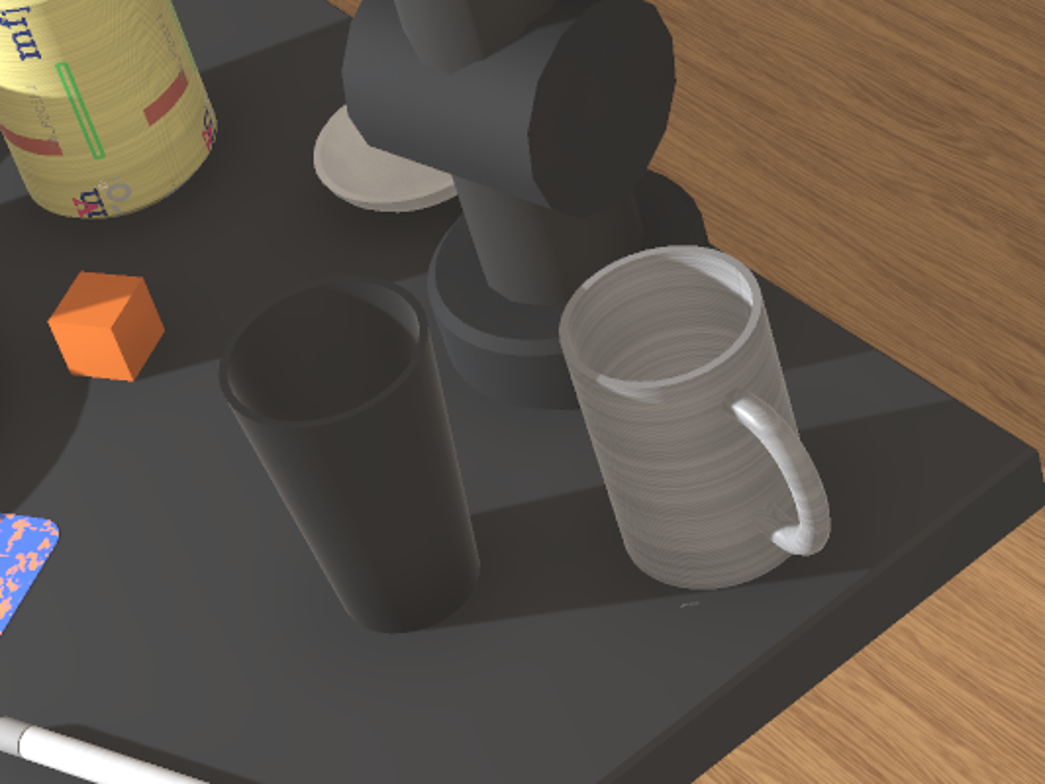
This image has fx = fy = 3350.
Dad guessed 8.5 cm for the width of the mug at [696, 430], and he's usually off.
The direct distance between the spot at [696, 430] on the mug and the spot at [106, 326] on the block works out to 28.3 cm.
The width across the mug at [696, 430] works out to 6.5 cm.
